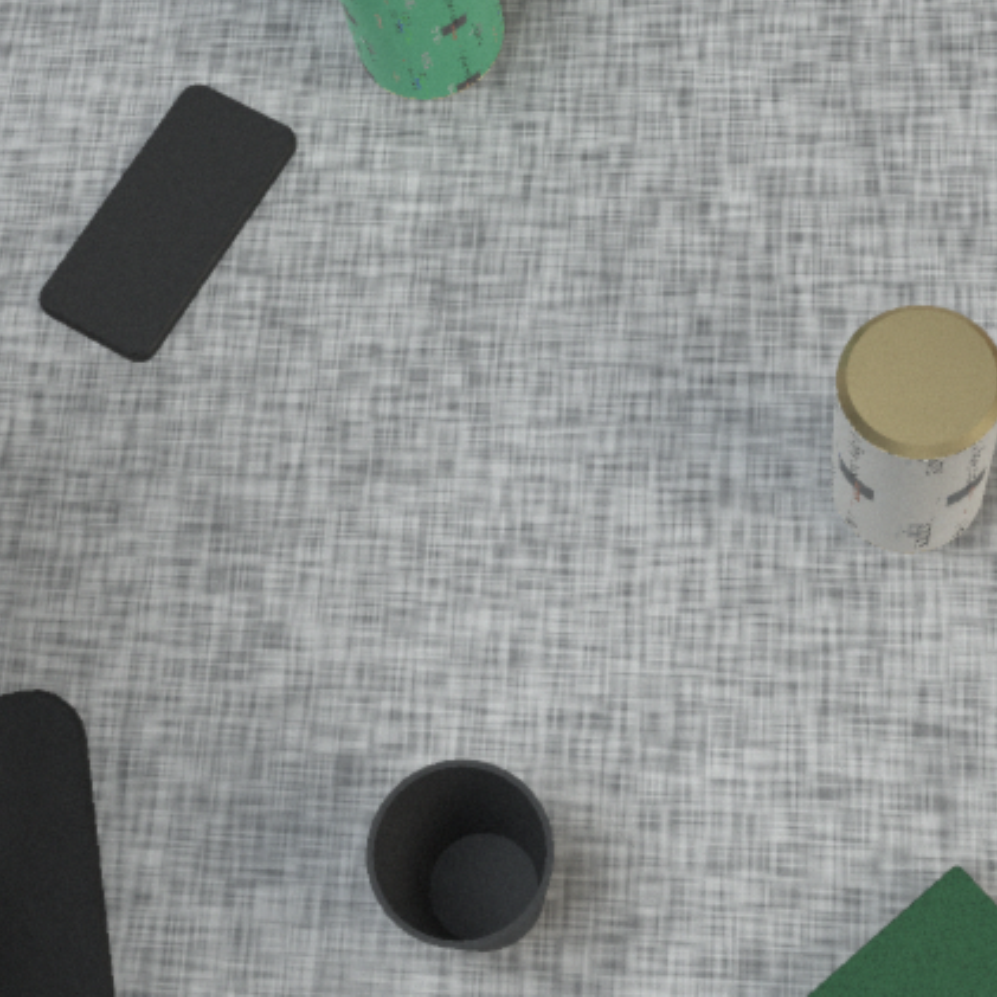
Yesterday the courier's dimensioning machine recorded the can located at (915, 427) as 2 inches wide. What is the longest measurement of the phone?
4.6 inches
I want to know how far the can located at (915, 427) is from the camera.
28.4 inches
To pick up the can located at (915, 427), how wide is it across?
2 inches
